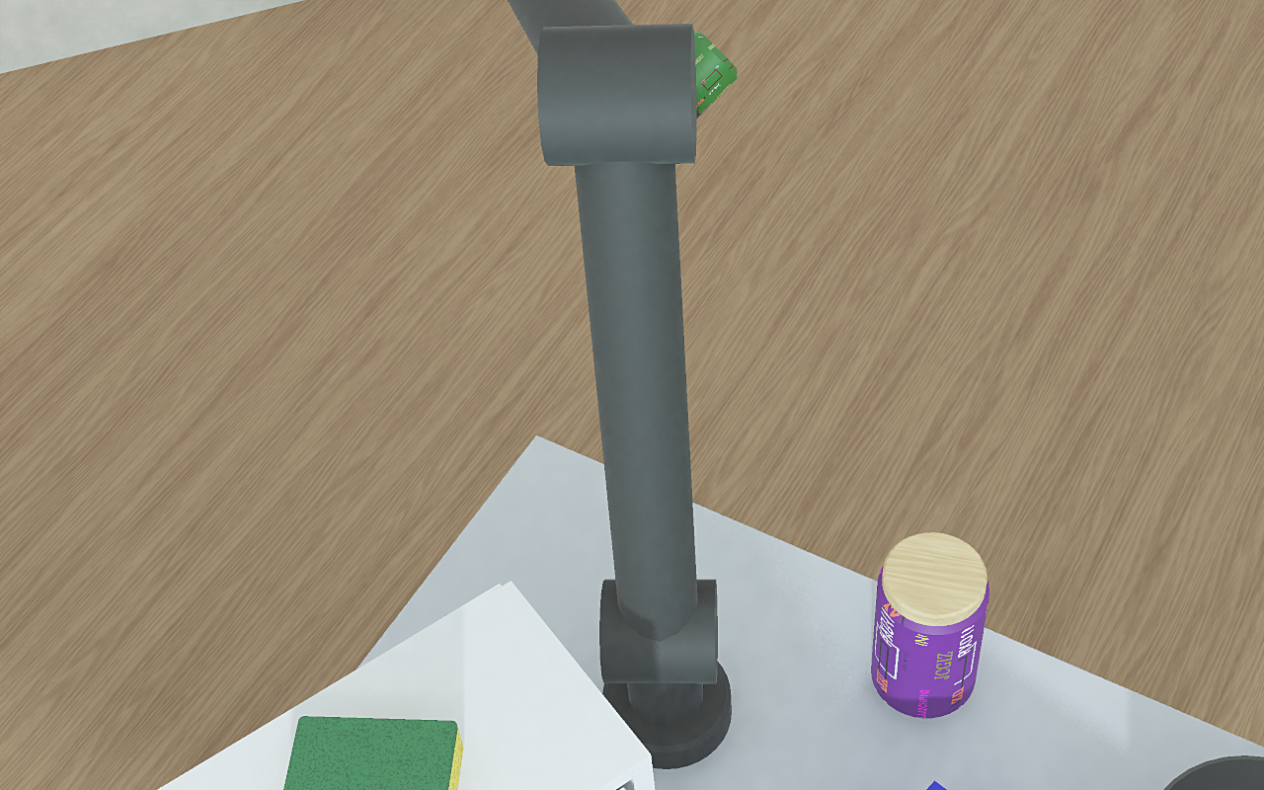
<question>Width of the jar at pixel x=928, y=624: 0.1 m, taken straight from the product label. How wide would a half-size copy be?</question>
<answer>0.05 m</answer>
